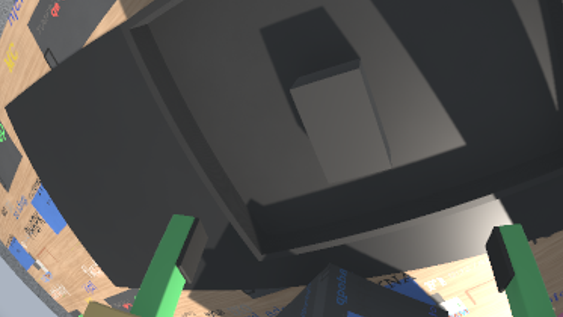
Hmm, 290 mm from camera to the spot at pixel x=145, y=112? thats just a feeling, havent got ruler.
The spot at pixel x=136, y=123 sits 240 mm from the camera.
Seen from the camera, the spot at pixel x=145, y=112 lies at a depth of 233 mm.
